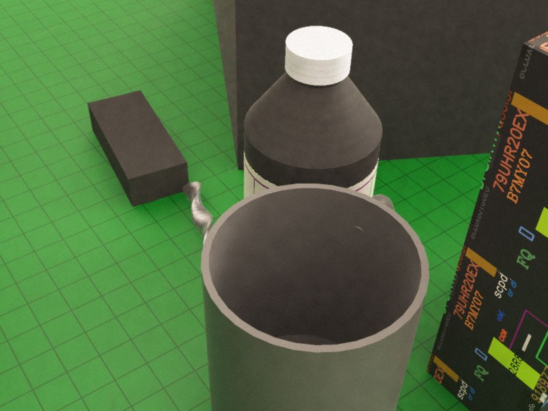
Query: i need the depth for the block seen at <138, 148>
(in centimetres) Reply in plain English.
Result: Its depth is about 46 cm.
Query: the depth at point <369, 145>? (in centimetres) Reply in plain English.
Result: It's about 33.1 cm away.
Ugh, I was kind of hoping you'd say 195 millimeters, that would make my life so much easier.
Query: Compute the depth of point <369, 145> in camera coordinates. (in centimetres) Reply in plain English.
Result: It's roughly 33.1 cm from the lens.
